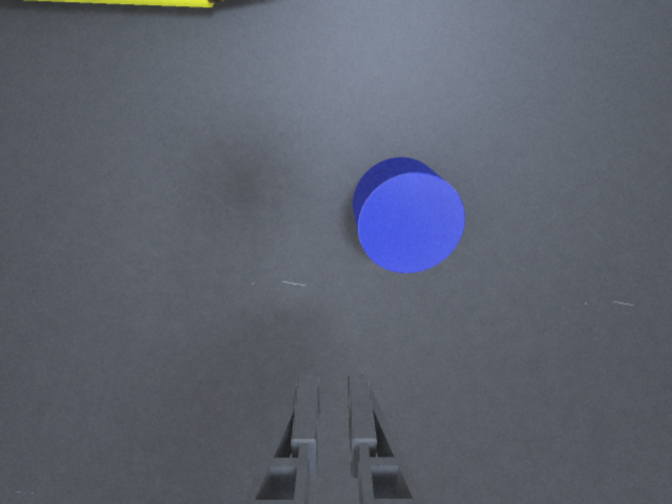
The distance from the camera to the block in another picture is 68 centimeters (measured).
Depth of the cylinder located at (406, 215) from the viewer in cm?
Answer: The z-distance from the camera to the cylinder located at (406, 215) is 14.7 centimeters.
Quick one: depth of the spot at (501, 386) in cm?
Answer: In camera coordinates, the spot at (501, 386) has a depth of 23.1 centimeters.
